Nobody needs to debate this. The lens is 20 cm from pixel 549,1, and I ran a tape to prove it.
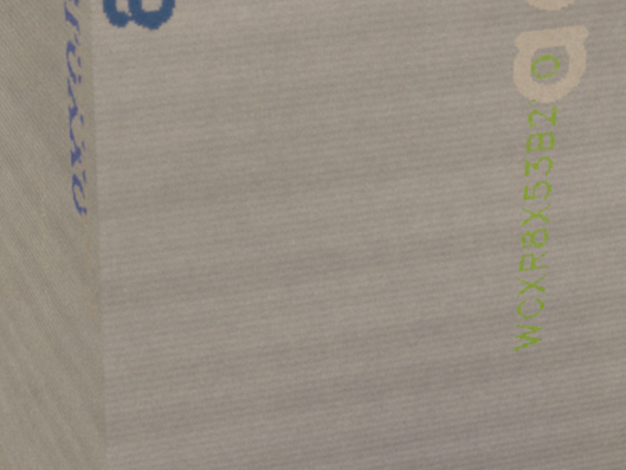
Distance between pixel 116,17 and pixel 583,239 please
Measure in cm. About 5.9 cm.
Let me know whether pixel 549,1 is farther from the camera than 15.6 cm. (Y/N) Y.
